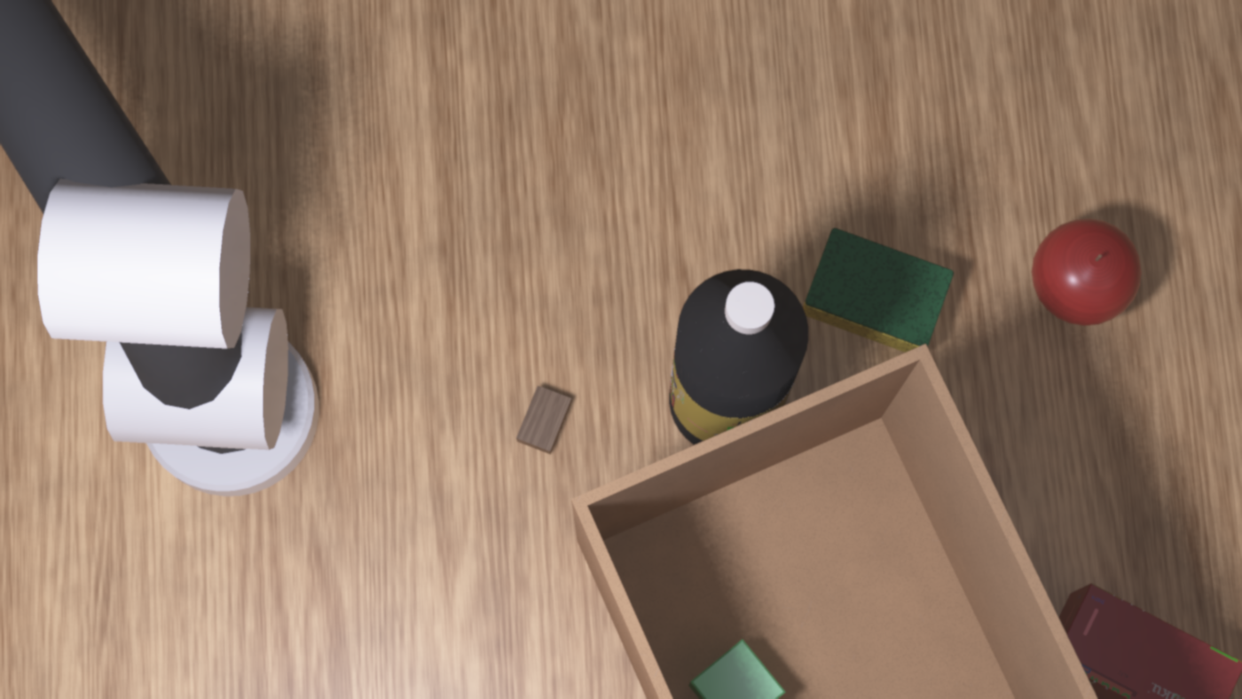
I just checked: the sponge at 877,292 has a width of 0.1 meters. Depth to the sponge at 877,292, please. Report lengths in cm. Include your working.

True size ≈ 10.0 cm (your figure)
Edge pixels: (816, 270), (939, 315)
Size in pixels = sqrt((939 - 816)^2 + (315 - 270)^2) = 131 px
Focal length ≈ 2150 px
Depth = focal length * true size / size in pixels = 2150 * 10.0 / 131 = 164.1 cm
